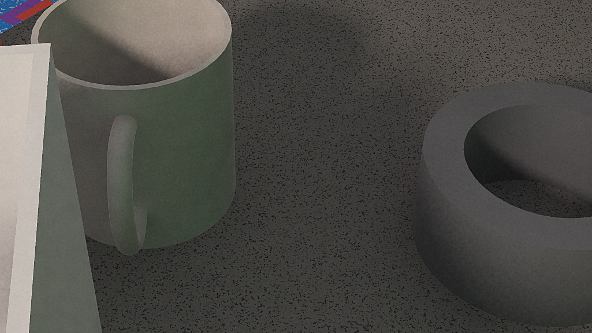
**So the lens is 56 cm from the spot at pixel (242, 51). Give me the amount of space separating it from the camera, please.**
56 cm.

